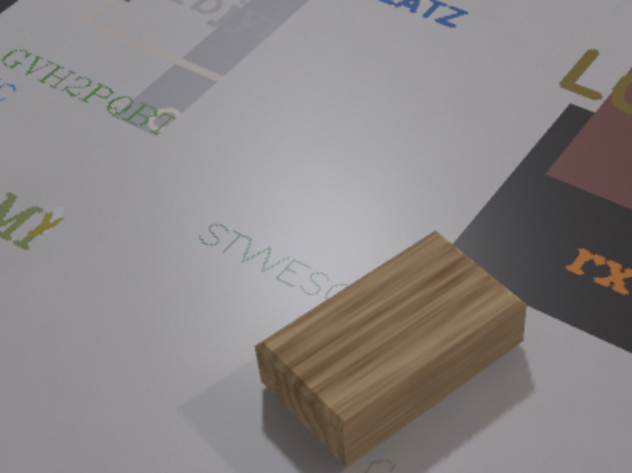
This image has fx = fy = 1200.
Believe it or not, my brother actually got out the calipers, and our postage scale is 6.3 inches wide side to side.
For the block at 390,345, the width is 1.3 inches.
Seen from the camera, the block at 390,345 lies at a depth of 10.4 inches.
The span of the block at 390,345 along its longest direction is 2.1 inches.
